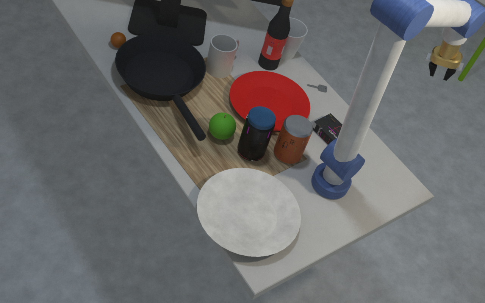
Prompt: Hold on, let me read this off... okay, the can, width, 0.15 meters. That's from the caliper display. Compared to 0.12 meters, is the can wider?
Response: yes

